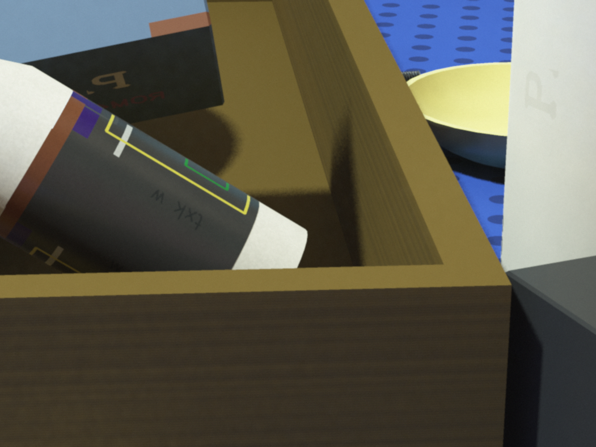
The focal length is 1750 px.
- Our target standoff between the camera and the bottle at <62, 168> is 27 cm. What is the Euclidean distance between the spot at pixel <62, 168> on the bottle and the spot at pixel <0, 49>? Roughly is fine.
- 9 cm
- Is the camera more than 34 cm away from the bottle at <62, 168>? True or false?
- true
